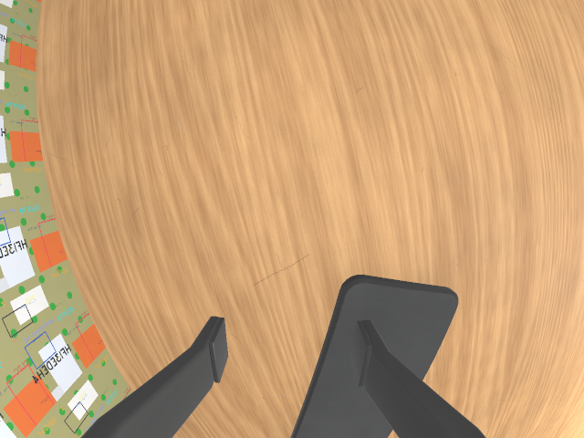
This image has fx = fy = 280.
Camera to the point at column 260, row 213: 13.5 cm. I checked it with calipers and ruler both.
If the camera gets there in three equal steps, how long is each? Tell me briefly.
That would be 4.5 cm.
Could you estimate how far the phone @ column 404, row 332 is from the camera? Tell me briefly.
It's 13.9 cm away.
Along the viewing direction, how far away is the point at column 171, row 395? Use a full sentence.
The camera is 7.5 cm from the point at column 171, row 395.
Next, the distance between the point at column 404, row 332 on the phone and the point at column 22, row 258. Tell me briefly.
It comes to 52.8 cm.
